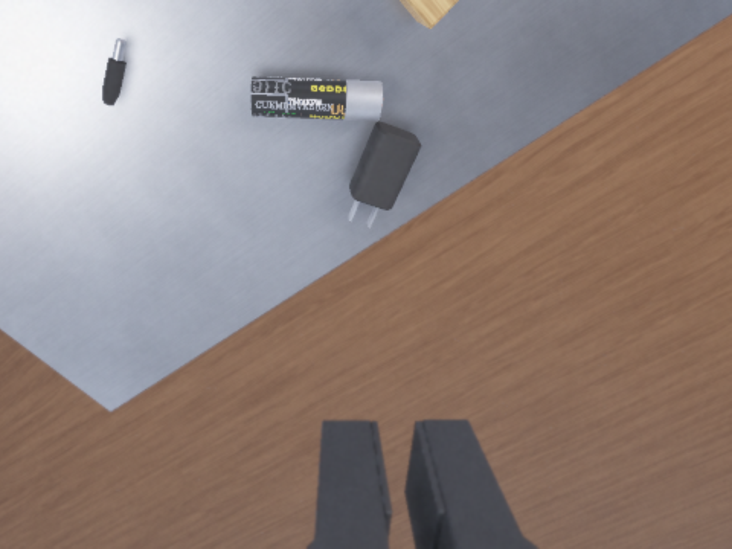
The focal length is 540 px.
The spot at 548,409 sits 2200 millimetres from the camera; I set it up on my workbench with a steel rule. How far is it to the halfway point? 1100 millimetres
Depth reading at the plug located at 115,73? 359 millimetres
